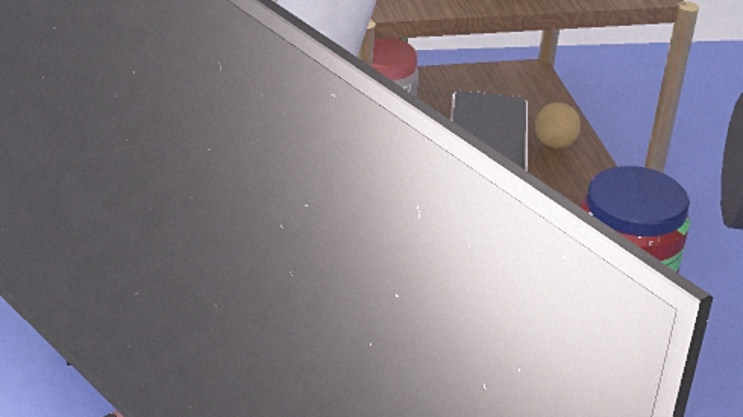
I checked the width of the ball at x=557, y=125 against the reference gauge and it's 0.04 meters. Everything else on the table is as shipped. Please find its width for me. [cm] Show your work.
True size ≈ 4.0 cm (from the question)
There's nothing to calculate: the width is 4.0 cm.
